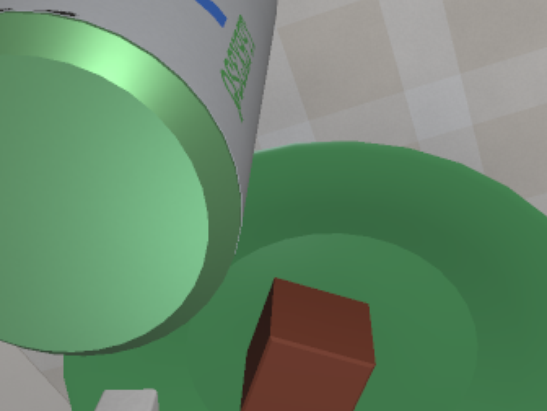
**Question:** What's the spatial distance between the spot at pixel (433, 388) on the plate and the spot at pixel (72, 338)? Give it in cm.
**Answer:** 19.7 centimetres

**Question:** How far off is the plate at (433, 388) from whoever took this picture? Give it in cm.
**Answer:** 27.9 centimetres

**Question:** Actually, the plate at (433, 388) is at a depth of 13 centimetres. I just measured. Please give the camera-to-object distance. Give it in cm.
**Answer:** 13 centimetres

